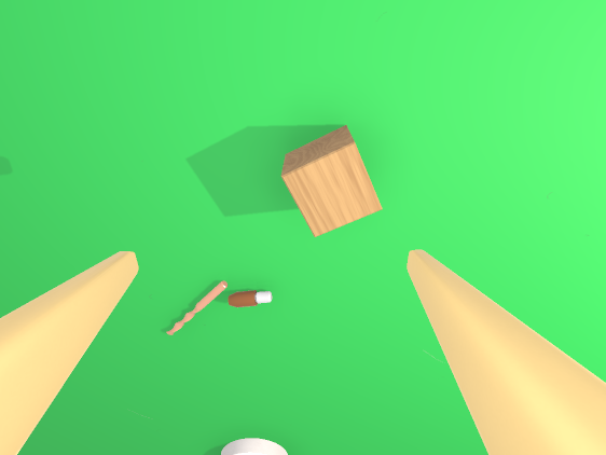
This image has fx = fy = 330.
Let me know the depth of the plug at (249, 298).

About 29.2 cm.

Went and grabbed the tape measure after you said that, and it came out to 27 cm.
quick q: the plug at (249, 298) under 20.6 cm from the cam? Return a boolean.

False

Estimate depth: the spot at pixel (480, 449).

About 39.4 cm.

